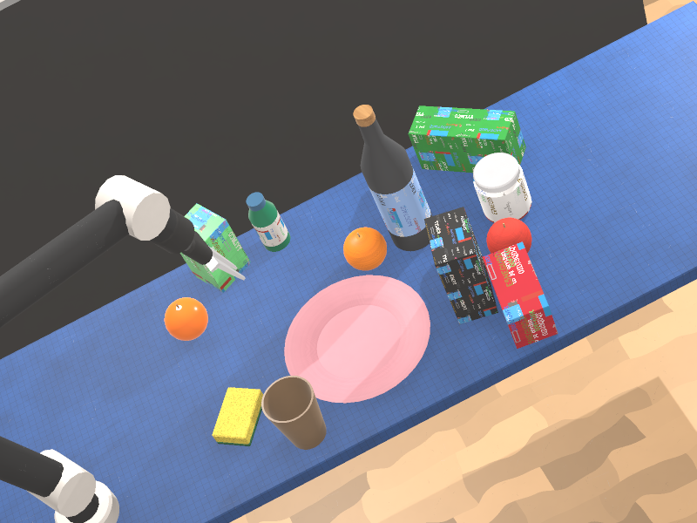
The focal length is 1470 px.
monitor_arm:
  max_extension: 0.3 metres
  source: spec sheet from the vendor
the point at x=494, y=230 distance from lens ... 2.3 metres.
